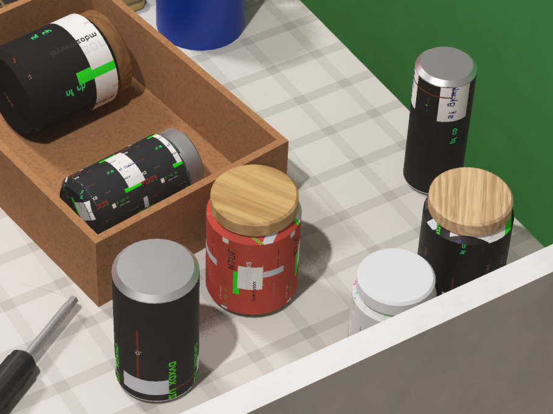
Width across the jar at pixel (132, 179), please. 0.05 m.
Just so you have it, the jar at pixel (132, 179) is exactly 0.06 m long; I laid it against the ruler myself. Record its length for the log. 0.06 m.
